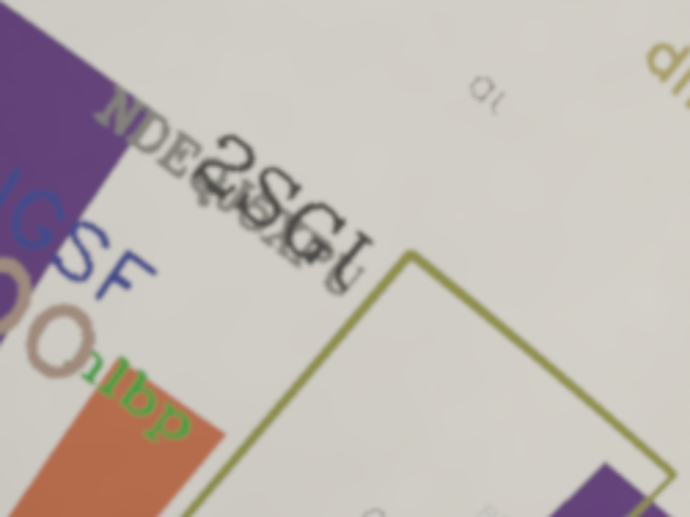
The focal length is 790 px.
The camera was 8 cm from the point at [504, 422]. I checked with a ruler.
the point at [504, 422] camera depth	8 cm
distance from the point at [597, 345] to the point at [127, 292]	5 cm
